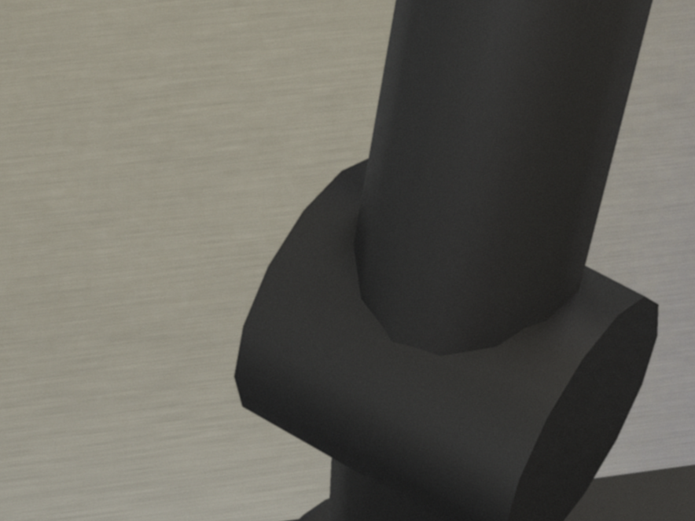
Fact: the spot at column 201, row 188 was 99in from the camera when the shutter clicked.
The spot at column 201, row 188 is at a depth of 99in.
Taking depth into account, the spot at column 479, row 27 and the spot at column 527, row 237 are 3.6in apart.
